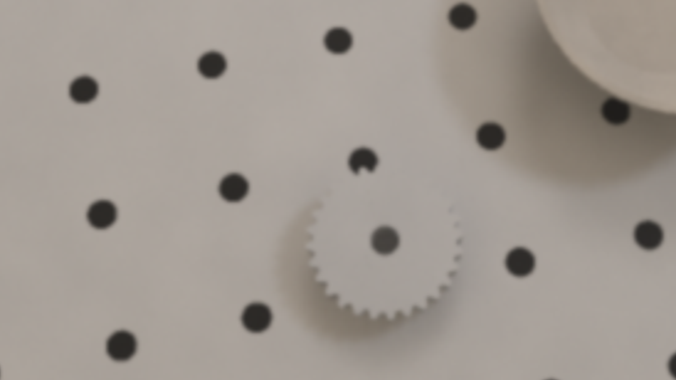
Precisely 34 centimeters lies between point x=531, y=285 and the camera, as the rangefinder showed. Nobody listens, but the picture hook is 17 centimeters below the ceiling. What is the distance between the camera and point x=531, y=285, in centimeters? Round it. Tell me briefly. It's 34 centimeters away.
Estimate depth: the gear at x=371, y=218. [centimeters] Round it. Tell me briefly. 33 centimeters.
